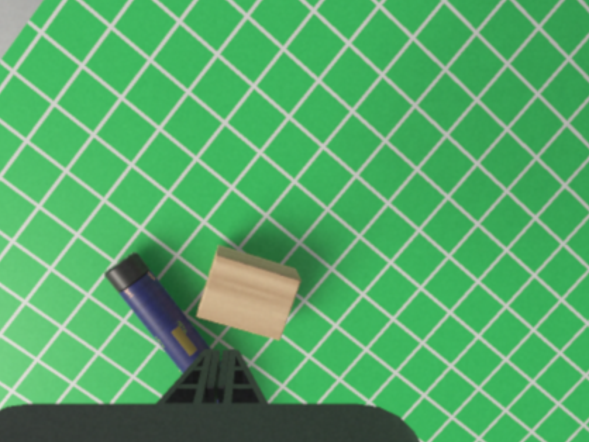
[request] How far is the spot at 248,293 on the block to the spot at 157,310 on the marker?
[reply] 4.5 centimetres
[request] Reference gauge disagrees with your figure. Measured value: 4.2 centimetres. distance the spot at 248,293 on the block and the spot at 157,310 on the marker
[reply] 4.2 centimetres
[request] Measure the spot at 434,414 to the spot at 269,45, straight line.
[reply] 20.2 centimetres
